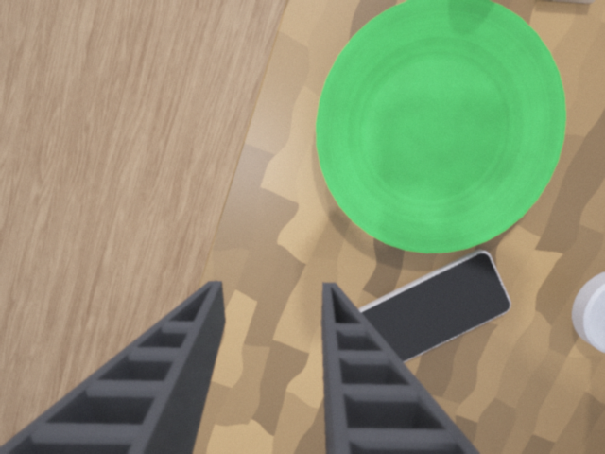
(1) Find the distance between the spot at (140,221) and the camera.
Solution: roughly 1014 mm
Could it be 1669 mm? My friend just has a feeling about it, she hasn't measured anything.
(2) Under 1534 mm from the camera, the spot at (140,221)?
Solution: yes
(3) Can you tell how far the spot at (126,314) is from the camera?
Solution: roughly 1060 mm
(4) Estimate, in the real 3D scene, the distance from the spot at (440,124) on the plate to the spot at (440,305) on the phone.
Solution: roughly 185 mm
